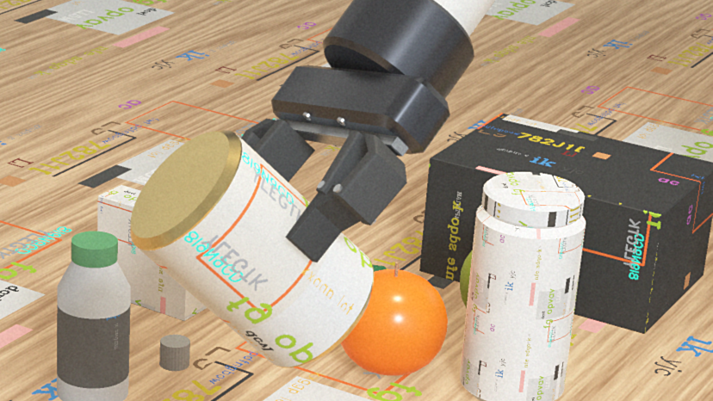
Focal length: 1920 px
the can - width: 72 mm
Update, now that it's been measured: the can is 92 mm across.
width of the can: 92 mm
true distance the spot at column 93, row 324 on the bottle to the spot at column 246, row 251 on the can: 420 mm
